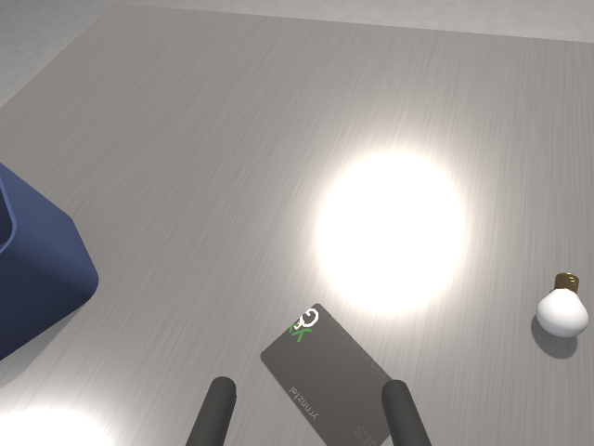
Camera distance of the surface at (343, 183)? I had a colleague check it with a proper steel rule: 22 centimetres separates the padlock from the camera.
29.6 centimetres

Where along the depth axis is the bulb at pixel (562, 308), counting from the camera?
20 centimetres

